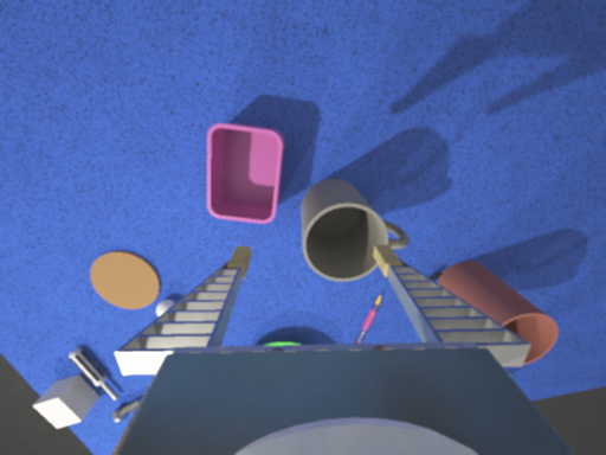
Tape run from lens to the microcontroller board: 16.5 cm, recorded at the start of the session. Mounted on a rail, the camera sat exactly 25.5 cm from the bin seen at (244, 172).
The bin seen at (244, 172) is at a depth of 25.5 cm.
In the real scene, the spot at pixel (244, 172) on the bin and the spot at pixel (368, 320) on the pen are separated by 22 cm, point to point.
